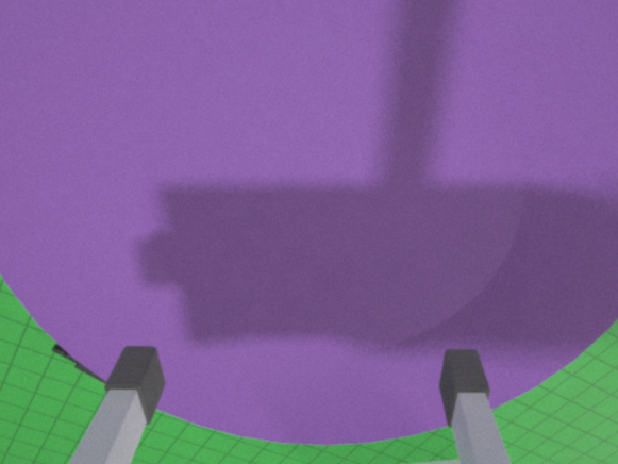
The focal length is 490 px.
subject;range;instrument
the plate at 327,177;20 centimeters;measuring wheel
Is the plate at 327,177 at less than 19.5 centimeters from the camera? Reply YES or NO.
NO
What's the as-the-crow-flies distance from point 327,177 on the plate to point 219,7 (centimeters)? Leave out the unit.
7.4
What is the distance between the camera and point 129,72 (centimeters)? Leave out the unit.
17.4
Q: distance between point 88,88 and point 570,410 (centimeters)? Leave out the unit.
30.8
